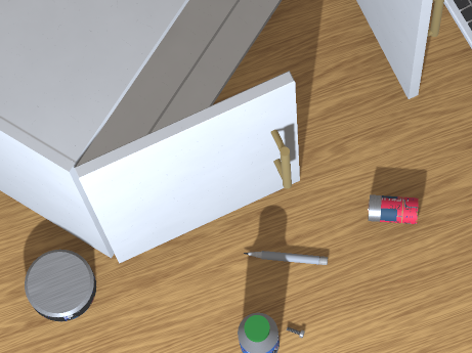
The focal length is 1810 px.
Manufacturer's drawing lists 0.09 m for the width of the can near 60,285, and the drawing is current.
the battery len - 0.06 m
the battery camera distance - 2.34 m
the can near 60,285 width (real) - 0.09 m
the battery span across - 0.03 m
